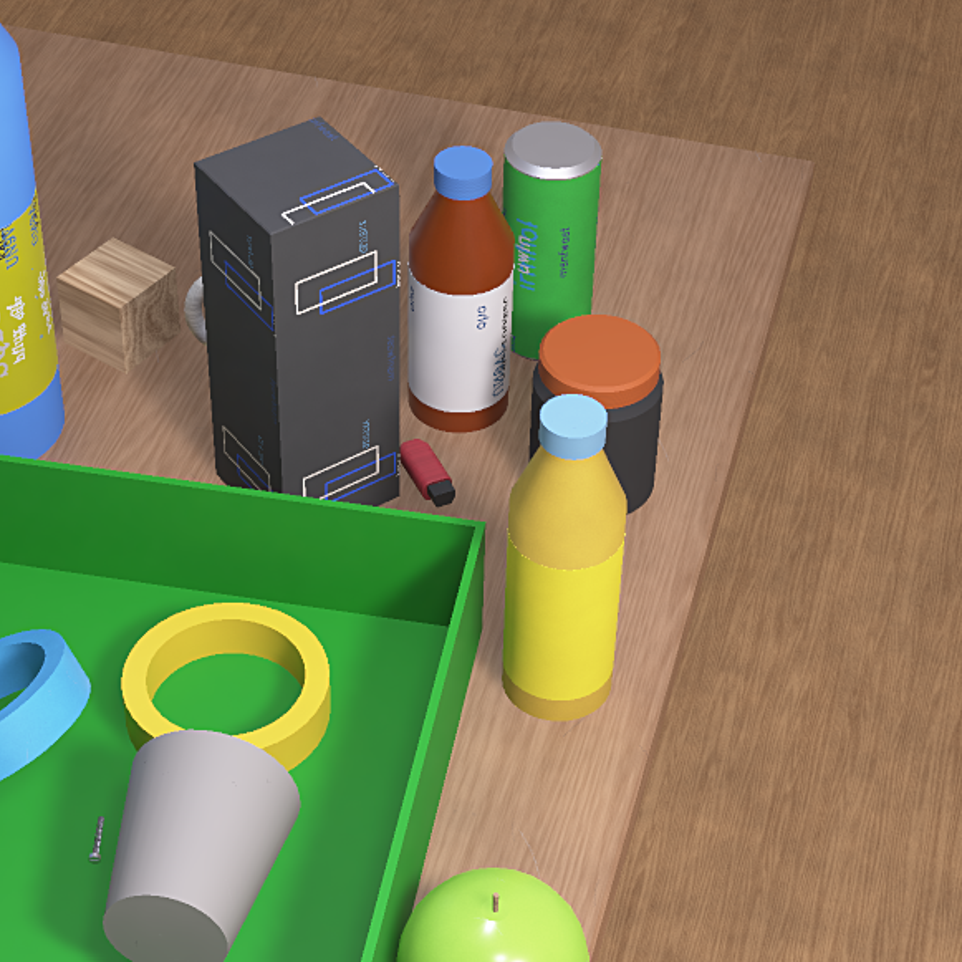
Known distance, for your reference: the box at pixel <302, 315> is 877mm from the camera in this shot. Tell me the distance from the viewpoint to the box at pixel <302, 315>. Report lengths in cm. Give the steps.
Depth = 87.7 cm, as given
Answer: 87.7 cm
